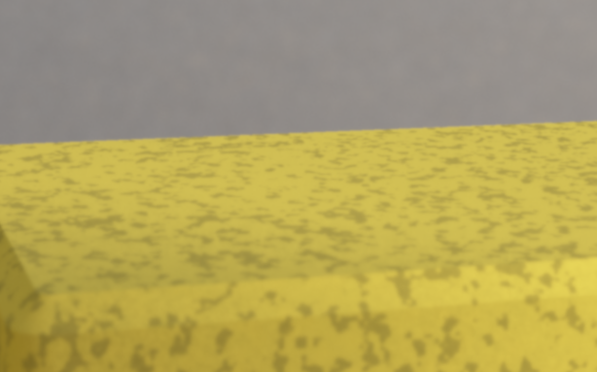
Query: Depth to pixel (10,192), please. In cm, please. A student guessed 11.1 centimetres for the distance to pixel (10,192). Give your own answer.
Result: The depth of pixel (10,192) is 12.5 centimetres.
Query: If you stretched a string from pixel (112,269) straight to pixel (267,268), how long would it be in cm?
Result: Between pixel (112,269) and pixel (267,268), the distance is 1 centimetre.
